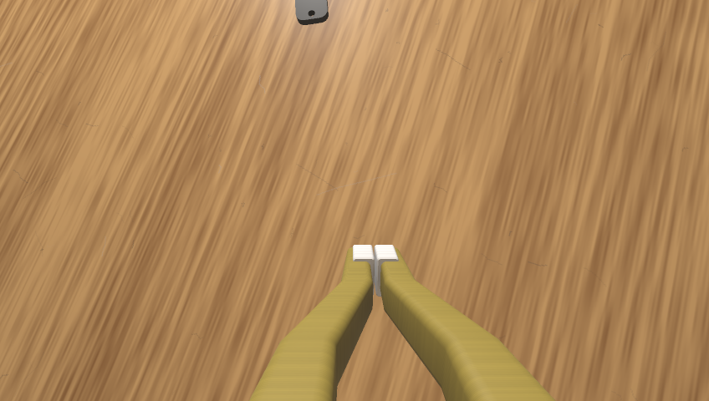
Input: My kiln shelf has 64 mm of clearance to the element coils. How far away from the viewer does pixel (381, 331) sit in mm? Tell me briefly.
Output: Estimated at 134 mm.
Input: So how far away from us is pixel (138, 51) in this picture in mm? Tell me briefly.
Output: 175 mm, roughly.
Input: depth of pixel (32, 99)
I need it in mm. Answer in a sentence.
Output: I'd say 177 mm.
